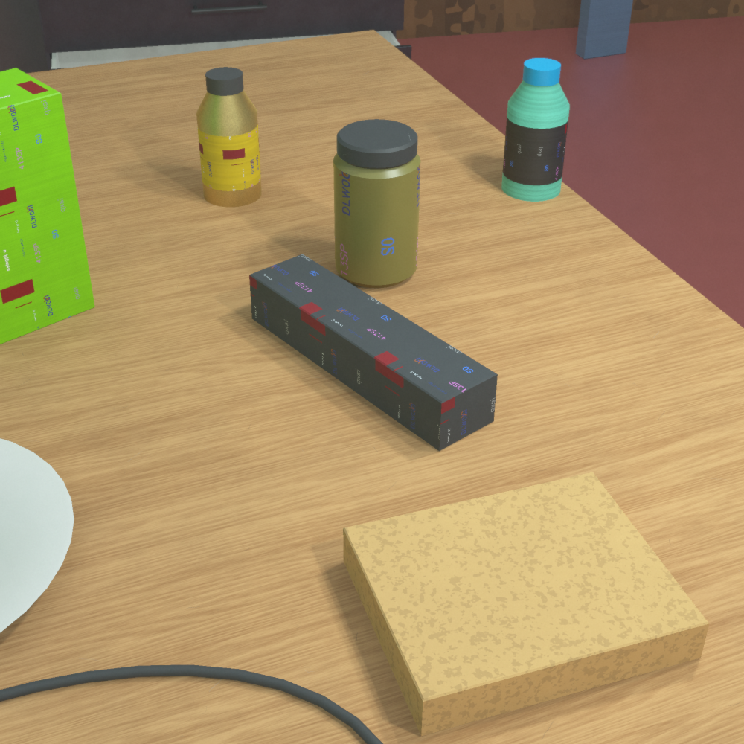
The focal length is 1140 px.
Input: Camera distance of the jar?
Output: Depth: 0.803 metres.
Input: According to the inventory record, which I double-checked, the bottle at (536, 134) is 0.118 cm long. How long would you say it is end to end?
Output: I think there's been a mix-up: it looks like 0.118 metres, not 0.118 cm.
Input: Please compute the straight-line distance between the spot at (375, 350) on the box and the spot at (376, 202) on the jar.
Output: My estimate is 0.139 metres.
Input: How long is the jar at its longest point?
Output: Maybe 0.122 metres.
